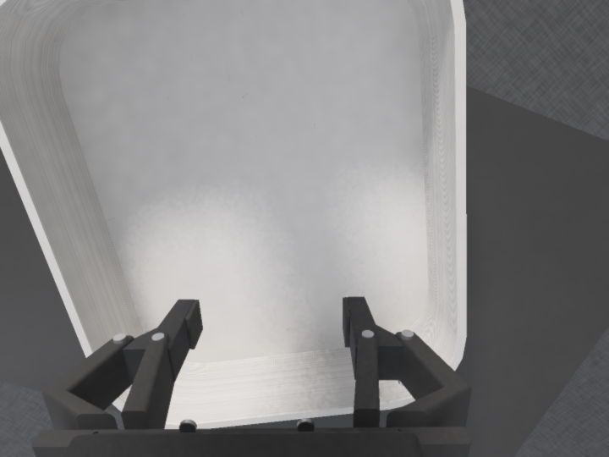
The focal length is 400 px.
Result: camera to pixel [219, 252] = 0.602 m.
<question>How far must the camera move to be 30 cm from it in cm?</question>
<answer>30.2 cm</answer>
